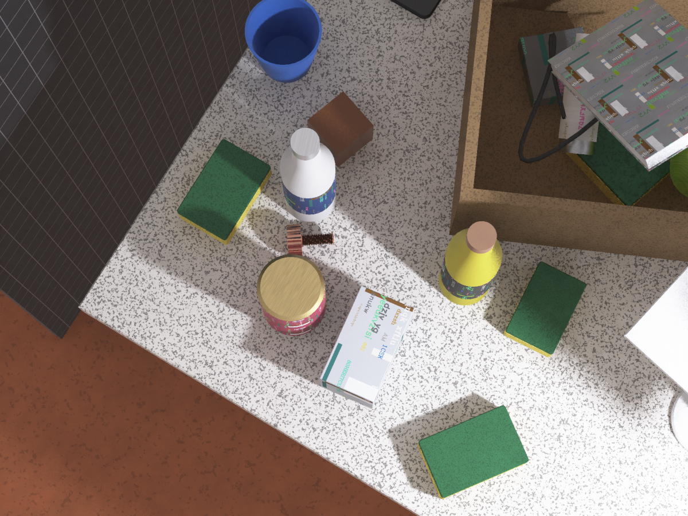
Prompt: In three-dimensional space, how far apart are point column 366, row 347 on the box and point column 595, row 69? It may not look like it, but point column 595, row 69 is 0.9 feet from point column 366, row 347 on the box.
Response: 0.9 feet.

